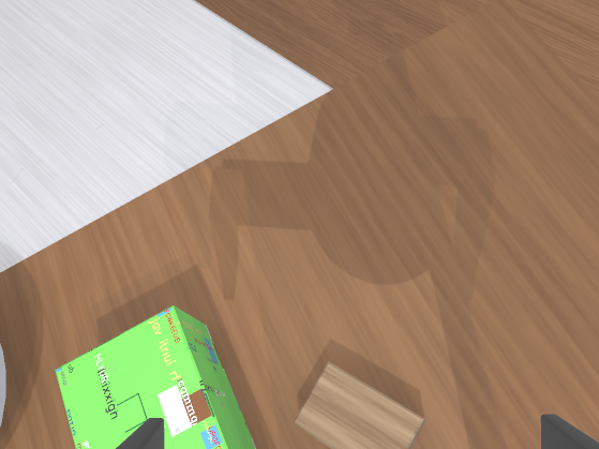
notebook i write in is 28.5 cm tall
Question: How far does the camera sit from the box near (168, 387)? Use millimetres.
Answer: 210 millimeters

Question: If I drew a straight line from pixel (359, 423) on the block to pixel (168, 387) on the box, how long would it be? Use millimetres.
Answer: 71 millimeters

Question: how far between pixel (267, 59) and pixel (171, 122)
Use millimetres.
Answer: 61 millimeters

